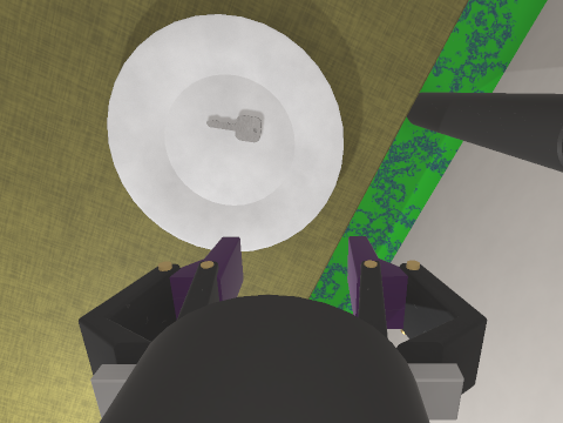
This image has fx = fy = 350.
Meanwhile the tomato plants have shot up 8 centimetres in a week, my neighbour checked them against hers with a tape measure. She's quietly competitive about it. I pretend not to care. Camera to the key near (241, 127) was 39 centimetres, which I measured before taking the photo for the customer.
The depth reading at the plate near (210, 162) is 41 centimetres.
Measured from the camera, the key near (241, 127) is 39 centimetres away.
